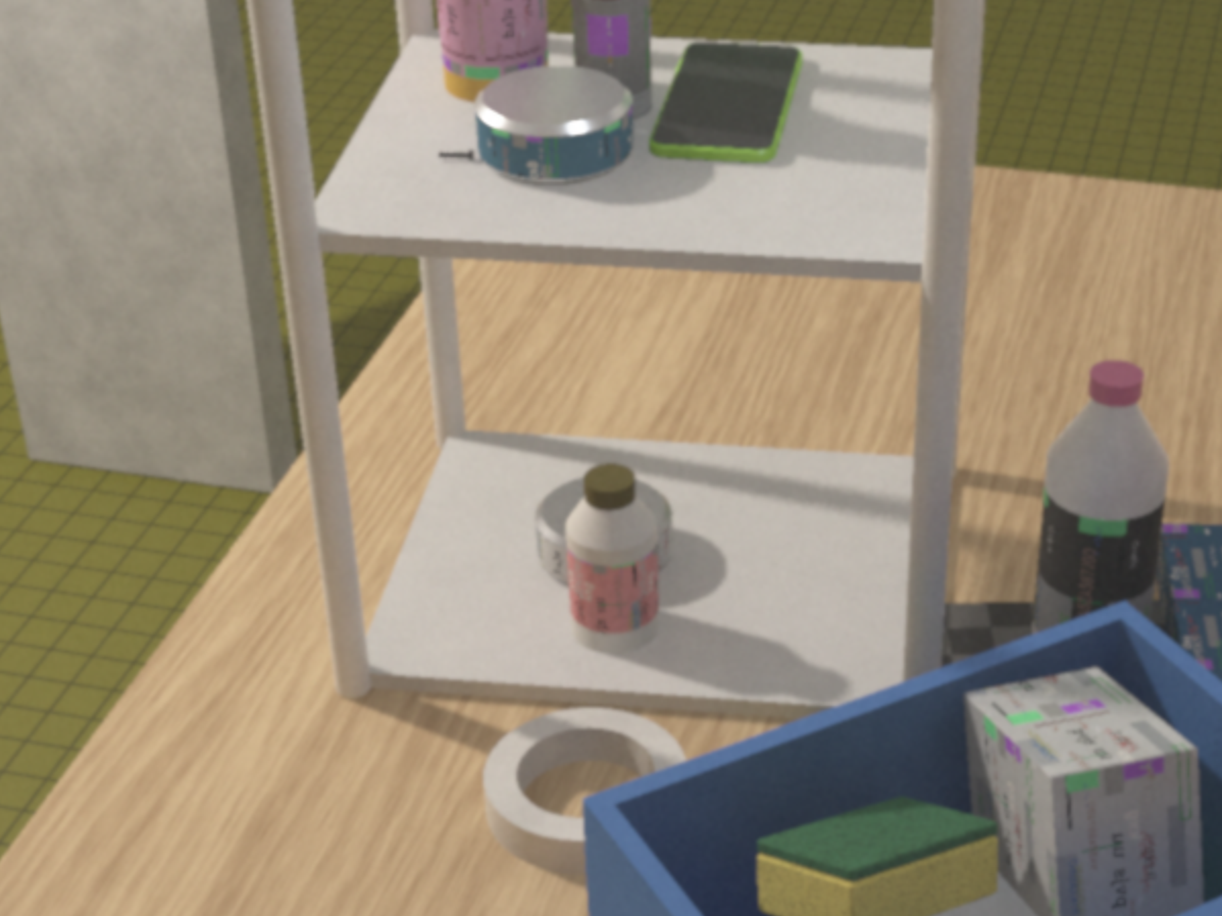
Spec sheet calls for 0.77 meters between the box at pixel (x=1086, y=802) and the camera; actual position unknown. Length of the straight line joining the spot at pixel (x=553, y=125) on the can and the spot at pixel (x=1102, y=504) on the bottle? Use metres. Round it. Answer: 0.37 meters
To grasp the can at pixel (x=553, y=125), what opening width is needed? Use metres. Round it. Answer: 0.08 meters
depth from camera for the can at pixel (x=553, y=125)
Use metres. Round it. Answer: 1.24 meters
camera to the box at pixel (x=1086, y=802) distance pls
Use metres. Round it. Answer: 1.02 meters
